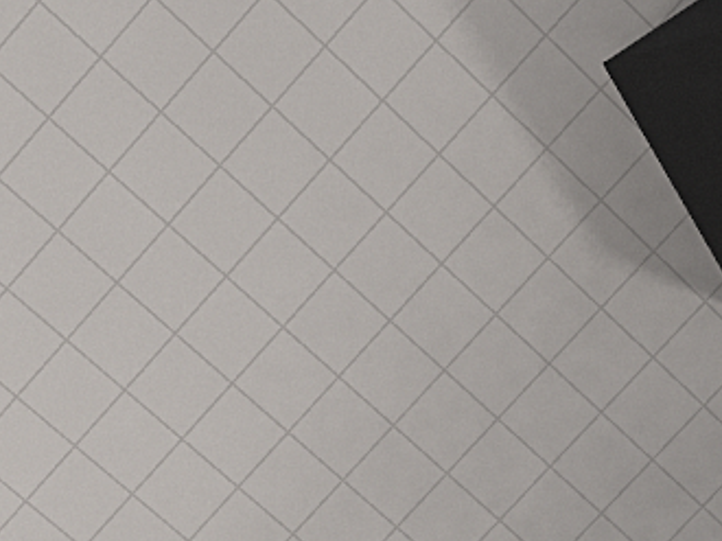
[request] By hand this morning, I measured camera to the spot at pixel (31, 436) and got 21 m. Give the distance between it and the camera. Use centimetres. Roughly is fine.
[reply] 21 m can't be right. It looks like about 21 centimetres.
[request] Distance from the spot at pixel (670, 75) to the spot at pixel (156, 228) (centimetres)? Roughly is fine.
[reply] roughly 9 centimetres
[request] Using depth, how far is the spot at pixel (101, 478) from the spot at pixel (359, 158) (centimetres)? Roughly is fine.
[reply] roughly 8 centimetres
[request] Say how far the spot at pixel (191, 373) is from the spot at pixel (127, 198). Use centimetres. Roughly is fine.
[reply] roughly 3 centimetres
